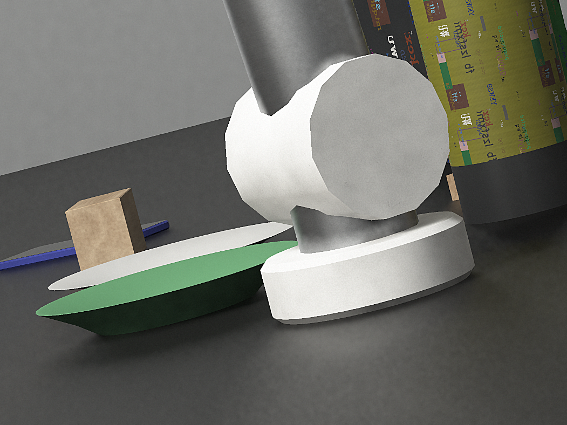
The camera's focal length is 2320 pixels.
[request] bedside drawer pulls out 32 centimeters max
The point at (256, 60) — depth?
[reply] 127 centimeters or so.
